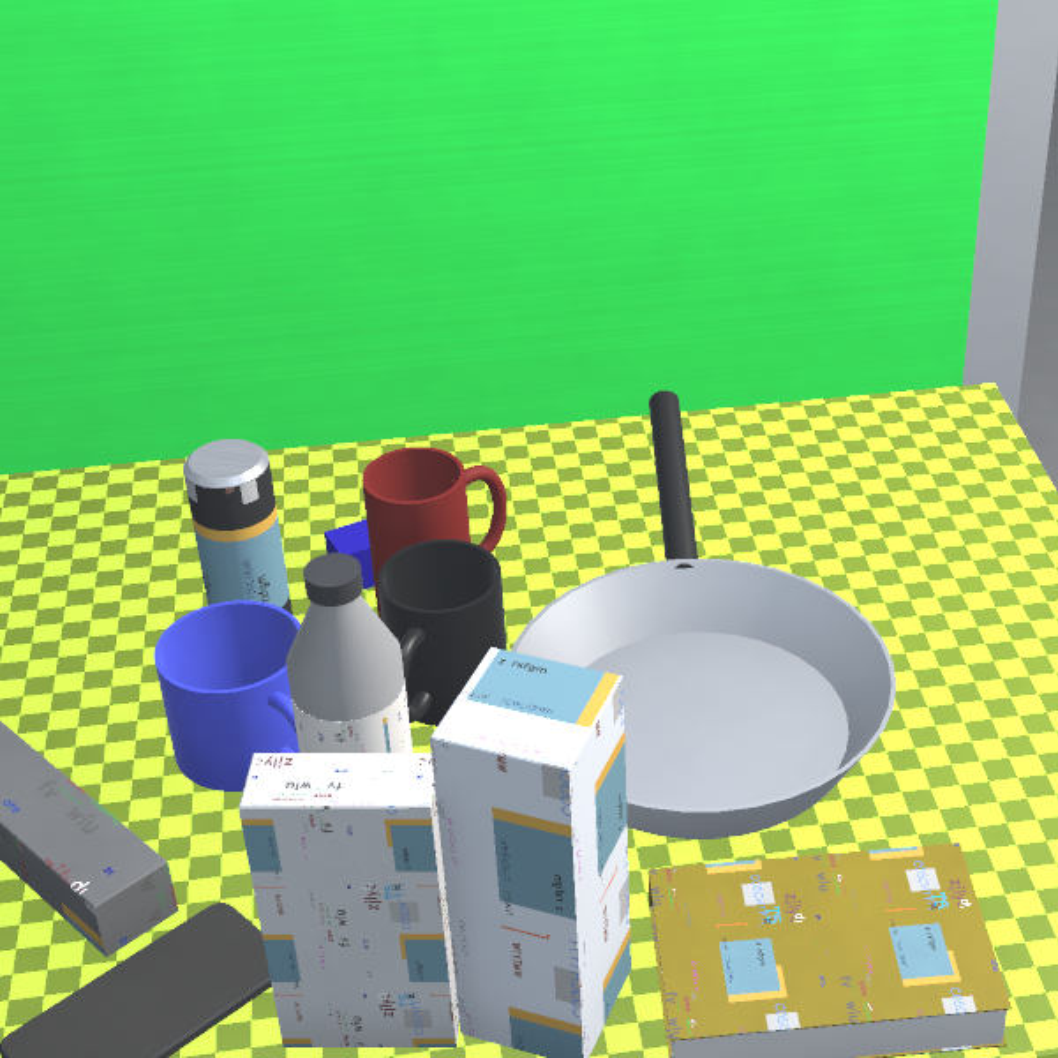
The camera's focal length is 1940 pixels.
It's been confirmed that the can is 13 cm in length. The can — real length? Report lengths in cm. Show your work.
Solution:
Actual size ≈ 13.0 cm (given)
Answer: 13.0 cm
